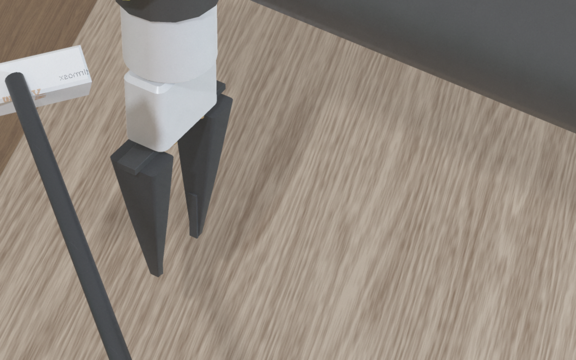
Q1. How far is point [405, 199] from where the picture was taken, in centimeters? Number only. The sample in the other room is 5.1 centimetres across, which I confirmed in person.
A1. 190.3

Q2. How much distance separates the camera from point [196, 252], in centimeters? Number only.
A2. 185.6

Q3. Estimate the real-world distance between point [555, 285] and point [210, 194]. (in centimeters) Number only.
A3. 30.5

